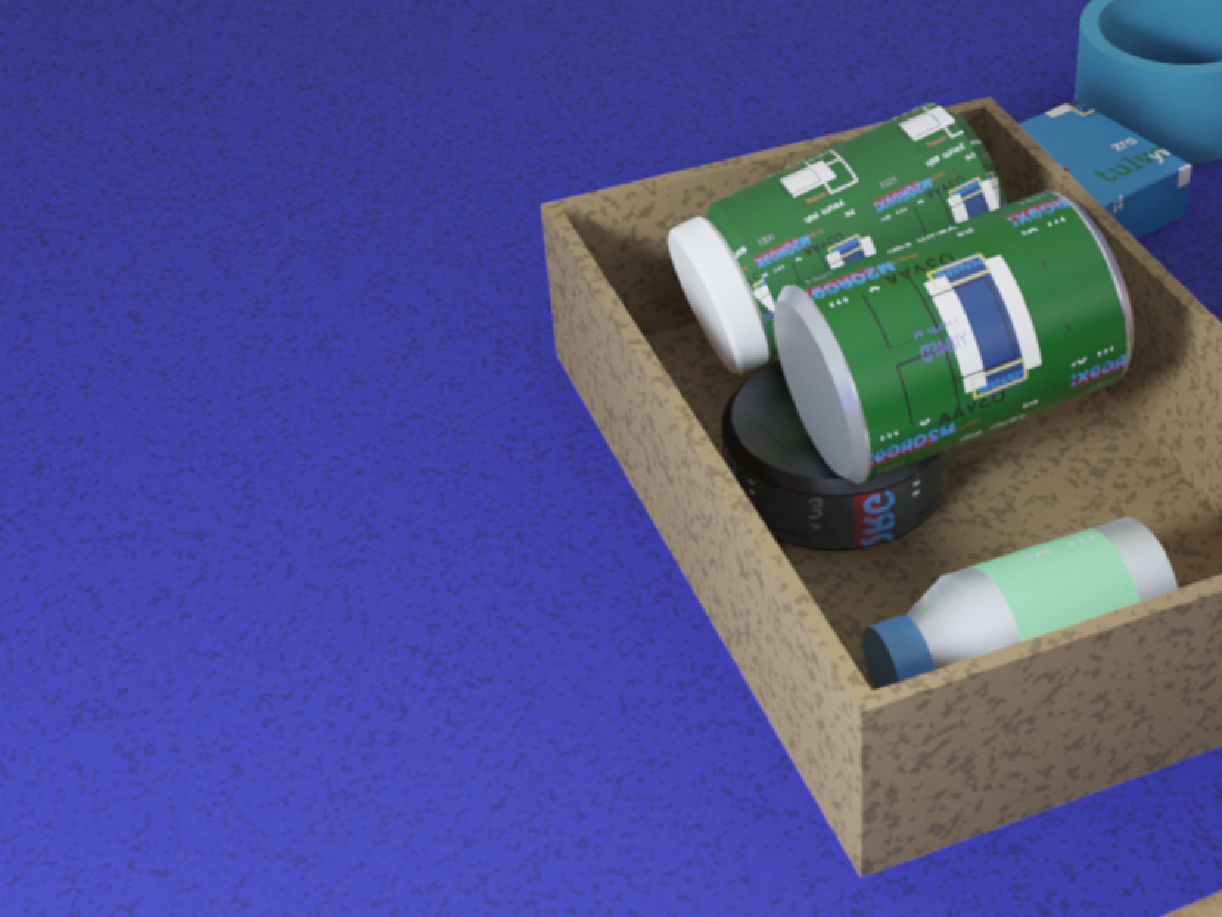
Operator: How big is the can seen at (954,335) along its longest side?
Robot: ~12.3 centimetres
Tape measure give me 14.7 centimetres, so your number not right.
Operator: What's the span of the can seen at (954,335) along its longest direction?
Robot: 14.7 centimetres
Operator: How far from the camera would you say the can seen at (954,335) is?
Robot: ~85 centimetres
